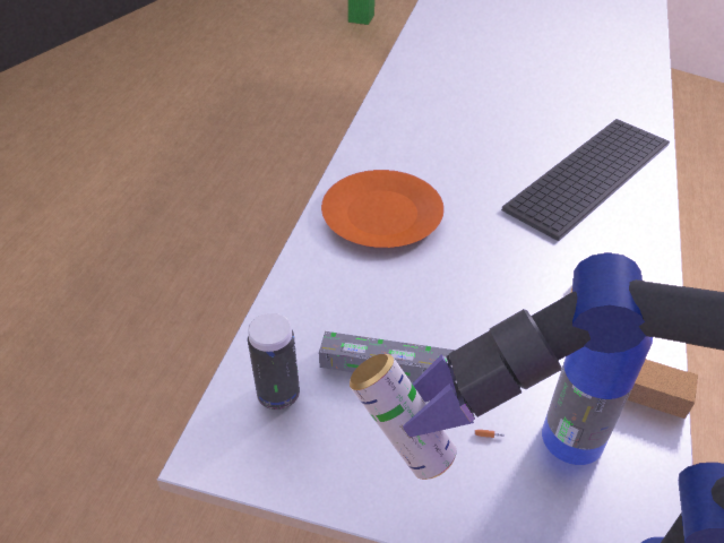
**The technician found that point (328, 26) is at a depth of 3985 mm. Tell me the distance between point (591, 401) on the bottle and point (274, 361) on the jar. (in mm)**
It comes to 413 mm.

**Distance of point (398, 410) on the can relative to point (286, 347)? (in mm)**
Straight line: 288 mm.

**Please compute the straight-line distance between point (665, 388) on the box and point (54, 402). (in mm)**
Straight line: 1806 mm.

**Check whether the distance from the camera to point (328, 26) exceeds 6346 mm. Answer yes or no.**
No

